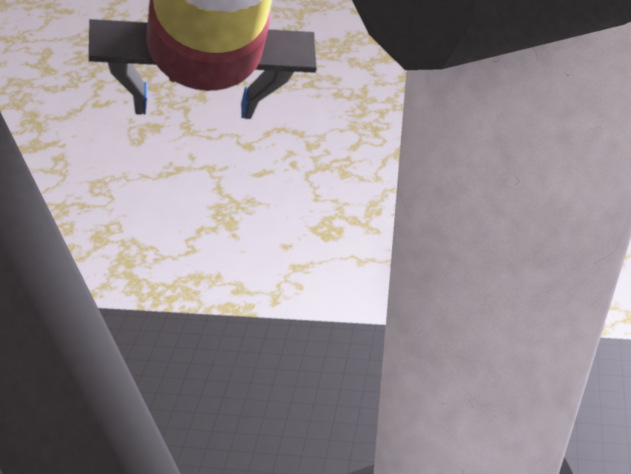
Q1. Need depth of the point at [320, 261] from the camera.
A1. 236.4 centimetres

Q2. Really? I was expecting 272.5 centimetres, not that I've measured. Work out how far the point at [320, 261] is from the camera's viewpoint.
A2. 236.4 centimetres

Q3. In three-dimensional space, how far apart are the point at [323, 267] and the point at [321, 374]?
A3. 160.3 centimetres

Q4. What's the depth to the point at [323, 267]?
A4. 234.4 centimetres

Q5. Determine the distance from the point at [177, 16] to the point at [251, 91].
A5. 12 centimetres

